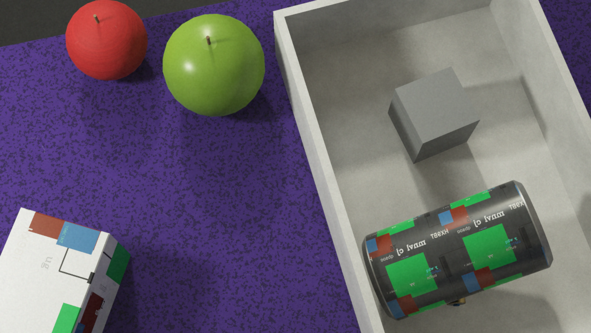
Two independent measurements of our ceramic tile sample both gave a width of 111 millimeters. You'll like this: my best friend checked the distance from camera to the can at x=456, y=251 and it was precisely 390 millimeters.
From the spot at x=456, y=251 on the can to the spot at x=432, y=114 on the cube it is 88 millimeters.
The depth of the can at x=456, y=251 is 390 millimeters.
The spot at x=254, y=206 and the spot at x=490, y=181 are 145 millimeters apart.
